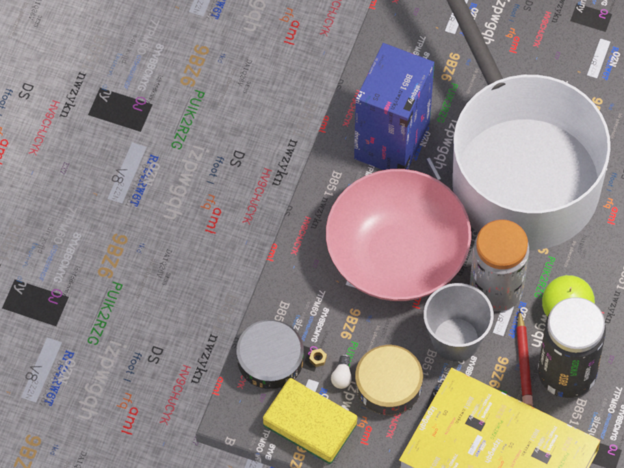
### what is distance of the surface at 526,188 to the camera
403 centimetres from the camera.

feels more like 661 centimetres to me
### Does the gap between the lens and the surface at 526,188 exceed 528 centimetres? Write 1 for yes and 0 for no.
0

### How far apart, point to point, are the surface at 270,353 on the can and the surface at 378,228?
Around 24 centimetres, point to point.

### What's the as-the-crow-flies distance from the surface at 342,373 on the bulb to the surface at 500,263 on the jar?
~25 centimetres

